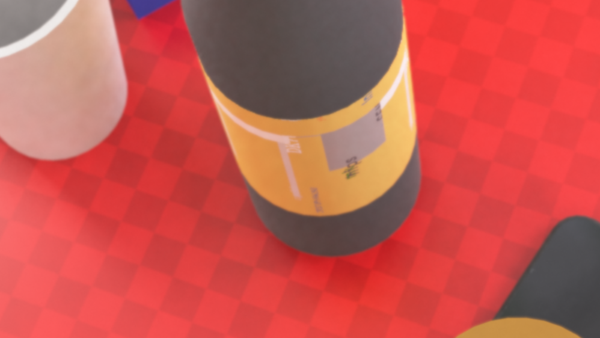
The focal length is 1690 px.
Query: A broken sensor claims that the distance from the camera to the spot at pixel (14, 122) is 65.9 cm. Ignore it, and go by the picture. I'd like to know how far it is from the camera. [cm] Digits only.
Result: 56
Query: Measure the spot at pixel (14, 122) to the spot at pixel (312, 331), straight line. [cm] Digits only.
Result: 12.2
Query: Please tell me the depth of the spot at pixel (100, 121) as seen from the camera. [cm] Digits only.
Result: 58.6
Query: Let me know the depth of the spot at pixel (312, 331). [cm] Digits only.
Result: 56.6
